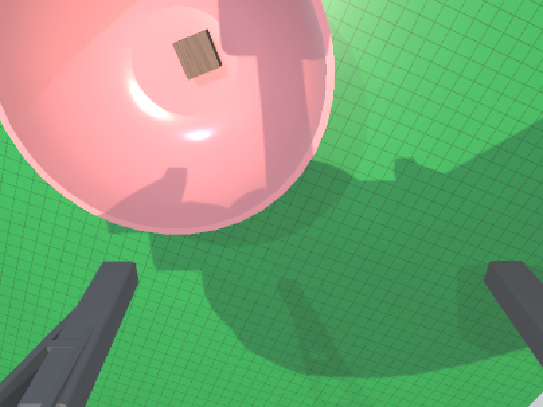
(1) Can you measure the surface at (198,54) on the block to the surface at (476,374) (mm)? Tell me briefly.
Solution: Somewhere around 277 mm.
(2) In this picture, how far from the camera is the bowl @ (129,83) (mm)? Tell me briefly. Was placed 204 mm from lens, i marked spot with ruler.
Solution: Depth: 204 mm.
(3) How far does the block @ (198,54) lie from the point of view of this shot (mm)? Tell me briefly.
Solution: That's 190 mm.
